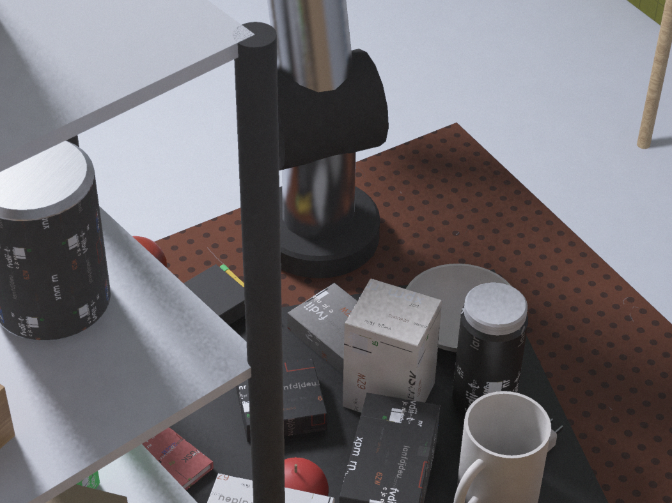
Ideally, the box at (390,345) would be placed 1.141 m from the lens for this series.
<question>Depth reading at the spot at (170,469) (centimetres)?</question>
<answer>approximately 143.4 cm</answer>
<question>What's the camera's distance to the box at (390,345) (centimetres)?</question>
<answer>approximately 141.5 cm</answer>
